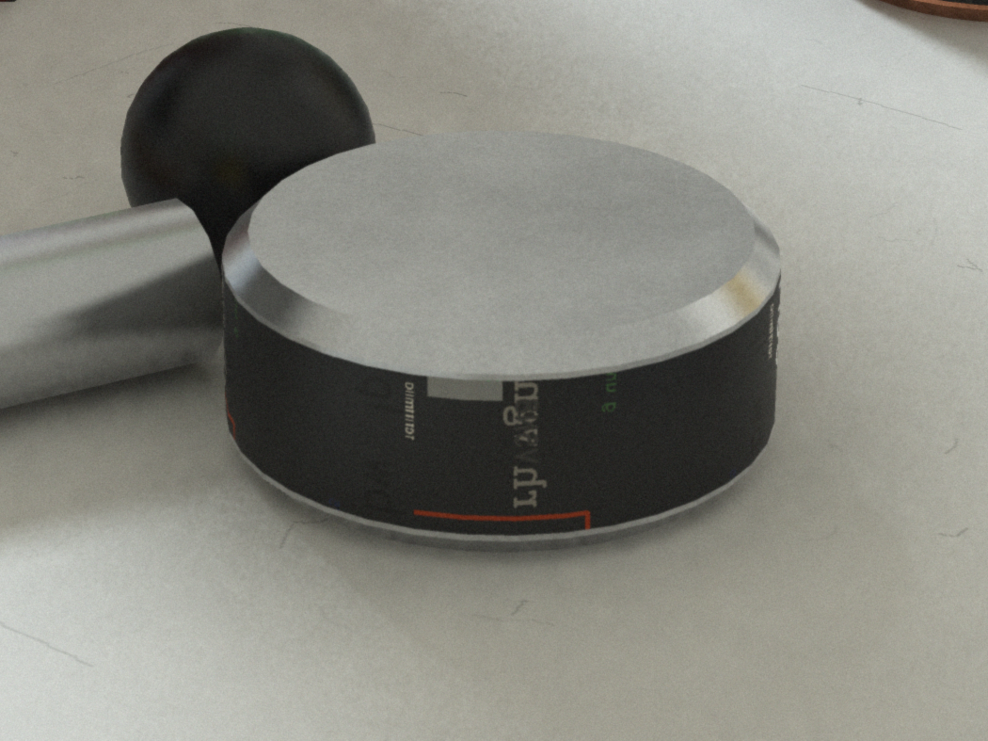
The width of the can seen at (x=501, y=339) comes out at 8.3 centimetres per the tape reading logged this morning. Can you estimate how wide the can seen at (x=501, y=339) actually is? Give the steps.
Physical span = 8.3 cm, as given
No estimate is needed, so the answer is 8.3 cm.
